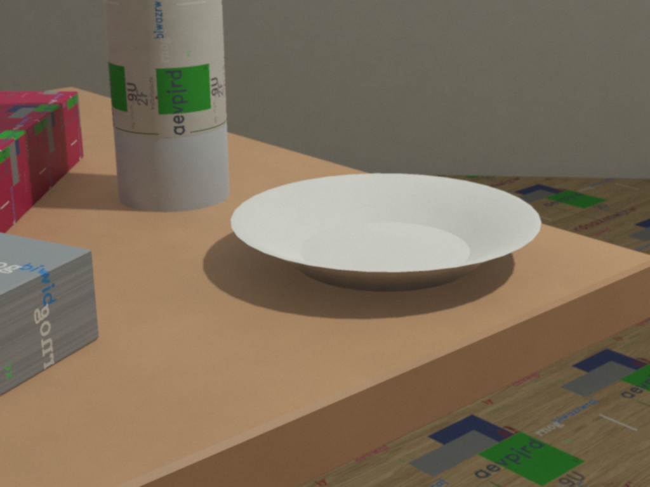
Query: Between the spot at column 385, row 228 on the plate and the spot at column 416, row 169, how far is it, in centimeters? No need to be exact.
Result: Approximately 281 centimetres
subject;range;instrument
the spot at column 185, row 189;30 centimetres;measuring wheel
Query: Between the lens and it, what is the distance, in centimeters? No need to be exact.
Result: 30 centimetres
